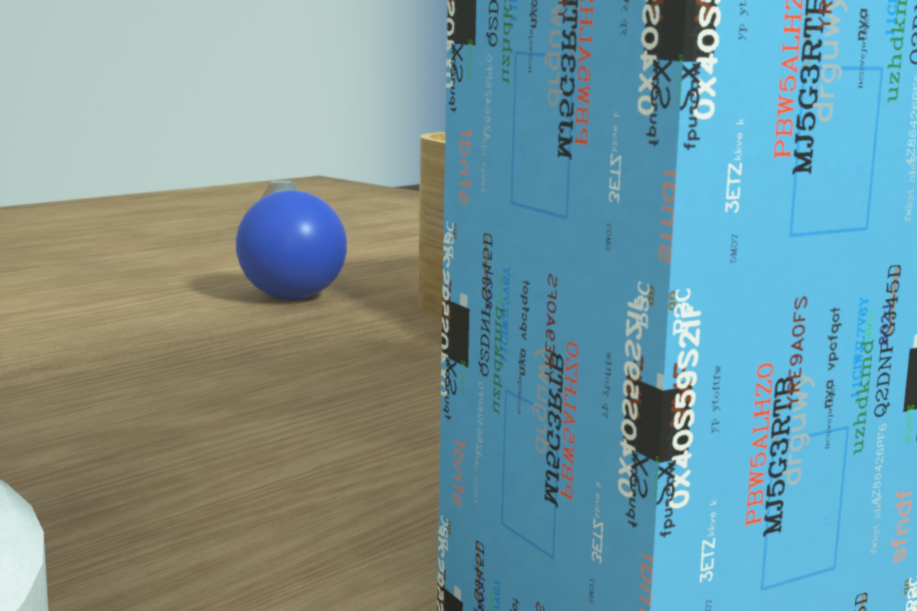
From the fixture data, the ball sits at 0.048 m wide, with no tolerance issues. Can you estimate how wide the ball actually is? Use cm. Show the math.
Physical span = 4.8 cm (as stated)
There's nothing to calculate: the width is 4.8 cm.
